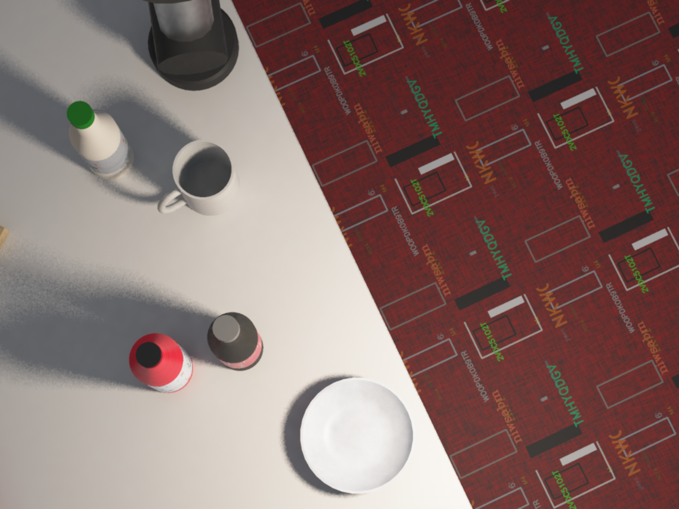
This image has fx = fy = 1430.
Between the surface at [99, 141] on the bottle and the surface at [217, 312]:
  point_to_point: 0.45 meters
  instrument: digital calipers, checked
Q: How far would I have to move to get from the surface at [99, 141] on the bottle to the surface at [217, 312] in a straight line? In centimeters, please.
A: 45 centimetres.
